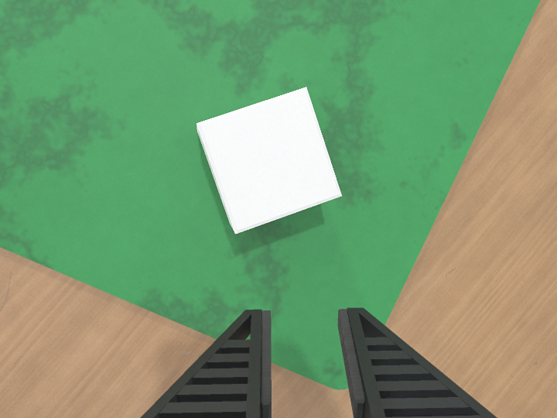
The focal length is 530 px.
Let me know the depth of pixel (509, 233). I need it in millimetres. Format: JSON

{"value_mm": 309}

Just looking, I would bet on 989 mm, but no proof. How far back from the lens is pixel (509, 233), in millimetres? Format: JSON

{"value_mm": 309}

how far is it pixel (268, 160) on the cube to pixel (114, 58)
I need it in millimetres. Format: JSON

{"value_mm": 102}

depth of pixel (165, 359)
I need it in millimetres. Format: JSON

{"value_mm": 285}

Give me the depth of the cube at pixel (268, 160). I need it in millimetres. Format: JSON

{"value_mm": 232}

